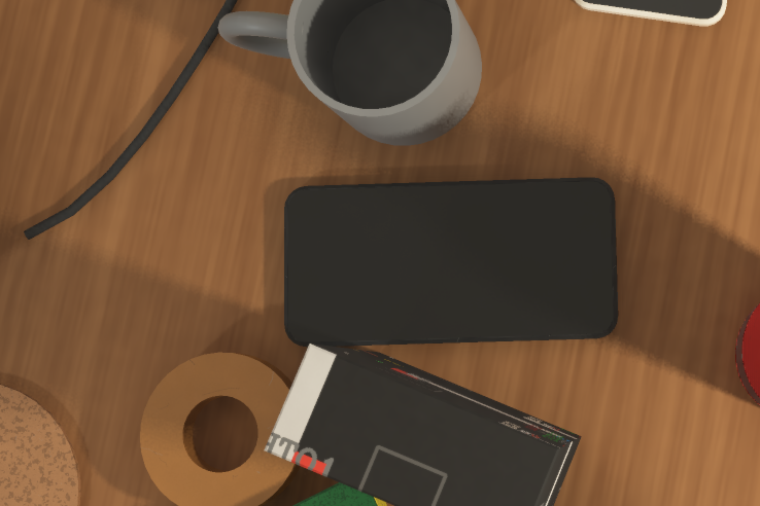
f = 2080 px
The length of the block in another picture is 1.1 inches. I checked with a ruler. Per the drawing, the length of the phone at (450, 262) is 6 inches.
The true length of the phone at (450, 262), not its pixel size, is 6 inches.
